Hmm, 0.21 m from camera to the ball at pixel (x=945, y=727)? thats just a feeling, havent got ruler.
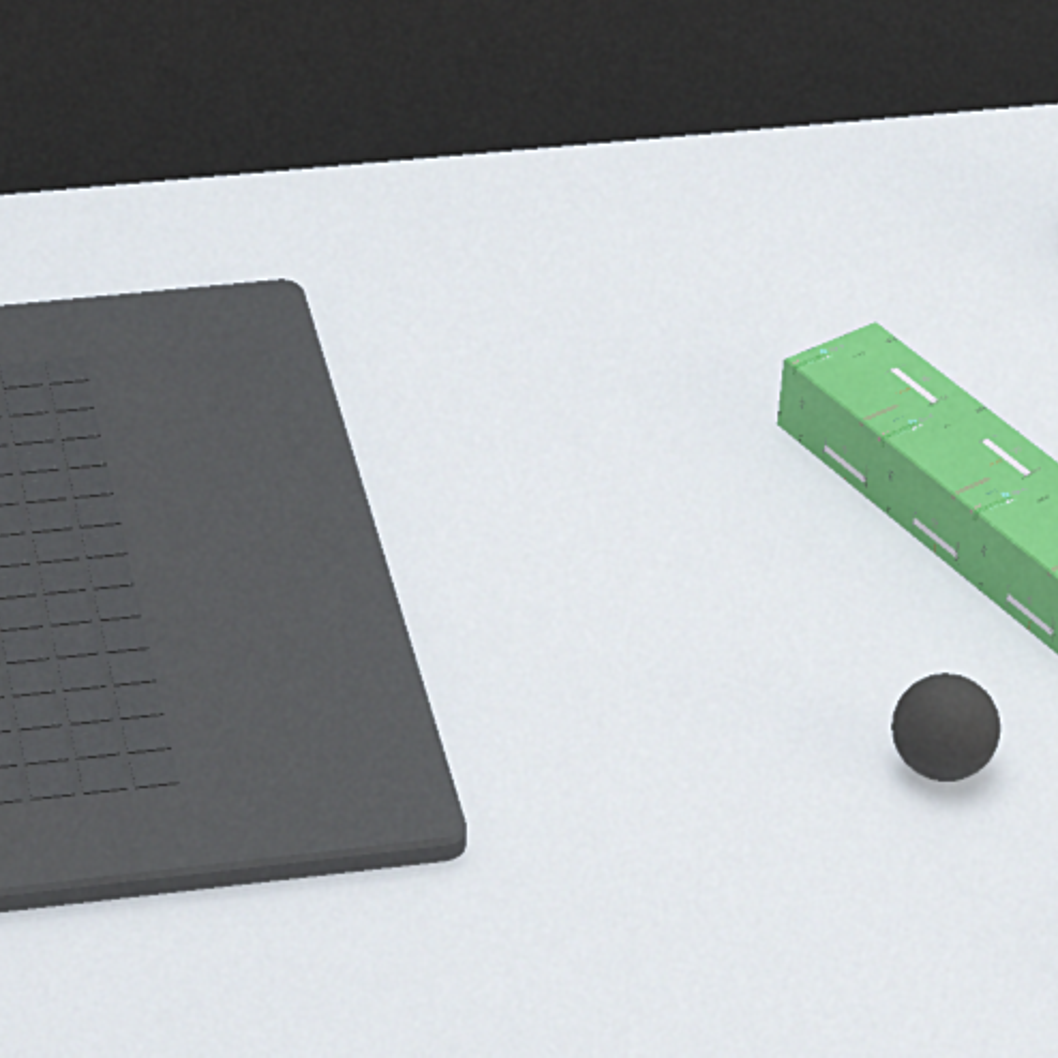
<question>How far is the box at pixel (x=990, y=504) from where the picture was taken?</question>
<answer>Close to 1.57 m.</answer>
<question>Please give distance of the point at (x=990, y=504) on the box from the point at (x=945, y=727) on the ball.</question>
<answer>Estimated: 0.13 m.</answer>
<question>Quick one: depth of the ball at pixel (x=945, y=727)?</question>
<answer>The ball at pixel (x=945, y=727) sits about 1.46 m away.</answer>
